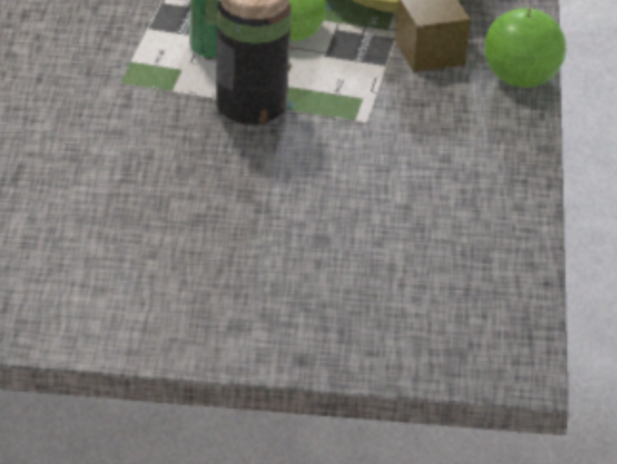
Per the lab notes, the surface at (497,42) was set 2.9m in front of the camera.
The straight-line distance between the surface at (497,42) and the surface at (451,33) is 0.07m.
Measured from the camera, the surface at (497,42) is 2.9m away.
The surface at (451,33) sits 2.94m from the camera.
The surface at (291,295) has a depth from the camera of 2.63m.
